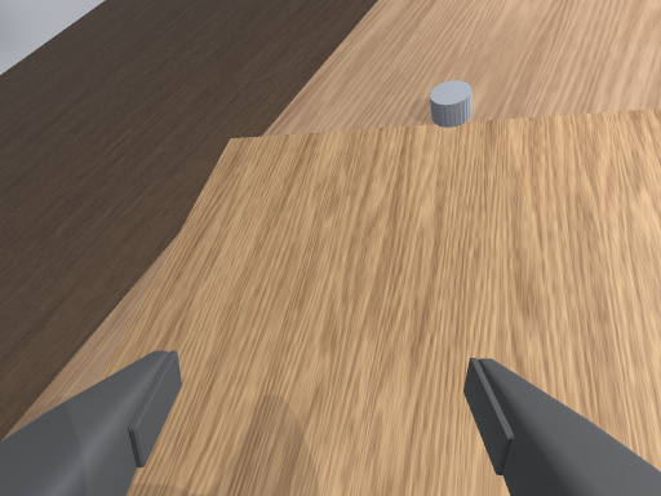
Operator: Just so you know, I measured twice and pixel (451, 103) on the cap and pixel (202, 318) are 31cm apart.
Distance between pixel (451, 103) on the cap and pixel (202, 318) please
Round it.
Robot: 31cm
